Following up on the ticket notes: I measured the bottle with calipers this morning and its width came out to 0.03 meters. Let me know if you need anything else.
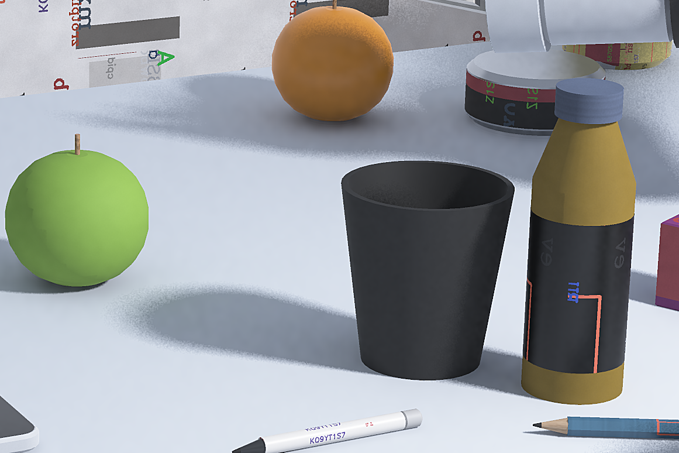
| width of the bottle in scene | 0.03 meters. |
